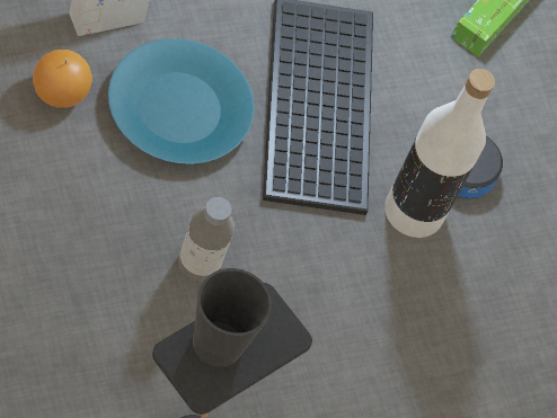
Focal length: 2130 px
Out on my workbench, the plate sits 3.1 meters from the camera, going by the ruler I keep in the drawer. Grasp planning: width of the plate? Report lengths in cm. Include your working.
Depth: about 310.0 cm, as given
Edges: (108, 100), (253, 100)
Apparent size = 253 - 108 = 145 px
Real size = depth * apparent size / focal length = 310.0 * 145 / 2130 = 21.1 cm
